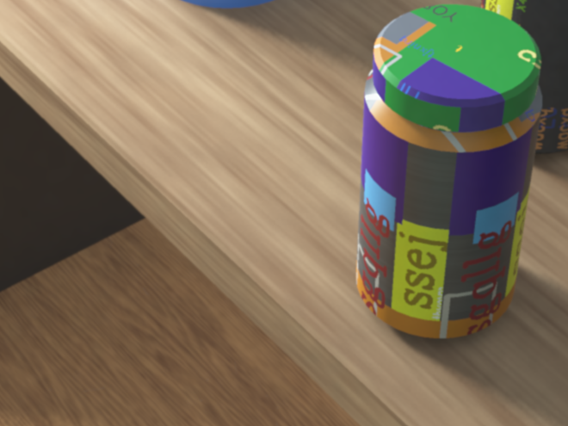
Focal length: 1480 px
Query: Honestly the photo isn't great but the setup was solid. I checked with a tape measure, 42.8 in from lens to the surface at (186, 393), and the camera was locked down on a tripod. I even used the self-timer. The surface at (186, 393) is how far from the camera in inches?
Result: 42.8 in
